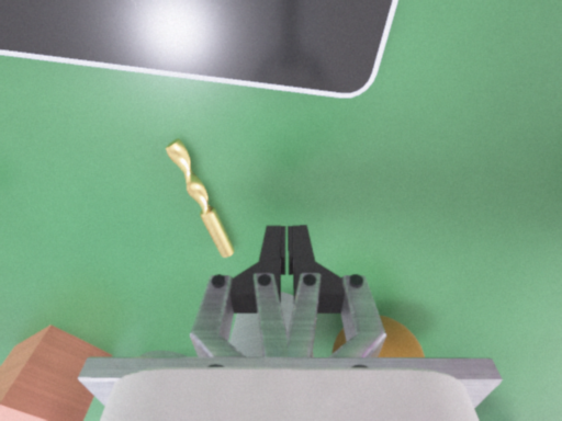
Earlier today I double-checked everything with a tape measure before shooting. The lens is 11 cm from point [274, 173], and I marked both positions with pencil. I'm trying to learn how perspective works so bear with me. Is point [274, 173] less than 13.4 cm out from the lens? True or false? True.
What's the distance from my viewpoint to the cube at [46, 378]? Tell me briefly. The depth of the cube at [46, 378] is 15.9 cm.
